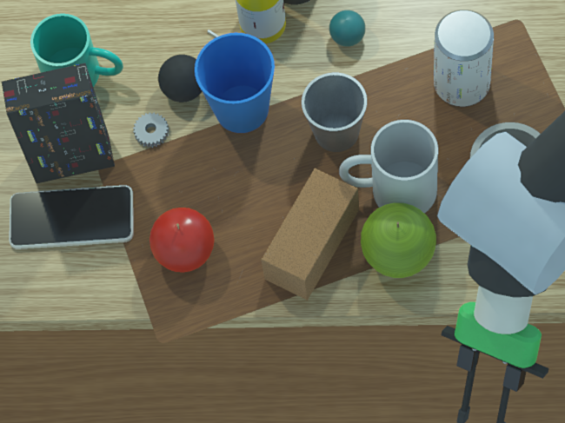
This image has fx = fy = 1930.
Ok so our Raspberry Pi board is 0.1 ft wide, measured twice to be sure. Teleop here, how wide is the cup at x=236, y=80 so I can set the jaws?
0.3 ft
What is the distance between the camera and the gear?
7.4 ft
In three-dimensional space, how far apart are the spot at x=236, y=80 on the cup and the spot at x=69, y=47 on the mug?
0.7 ft
